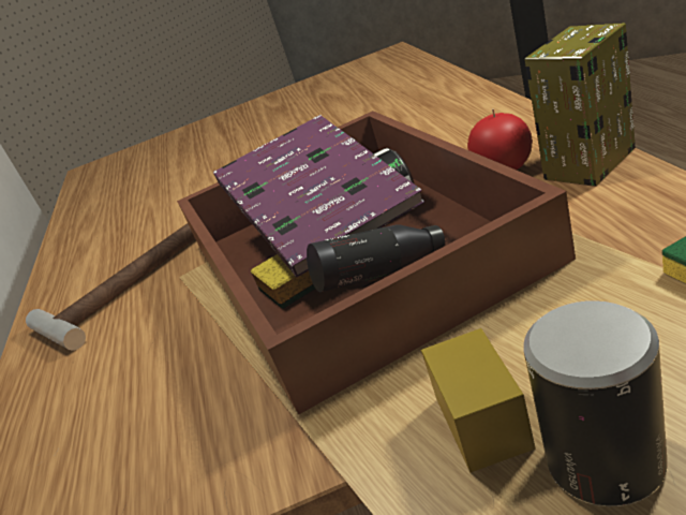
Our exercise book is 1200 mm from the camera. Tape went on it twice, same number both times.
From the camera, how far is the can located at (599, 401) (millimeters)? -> About 354 mm
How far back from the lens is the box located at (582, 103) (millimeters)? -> About 676 mm
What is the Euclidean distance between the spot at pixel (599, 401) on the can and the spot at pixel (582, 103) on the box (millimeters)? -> About 416 mm
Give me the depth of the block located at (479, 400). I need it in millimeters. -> About 436 mm
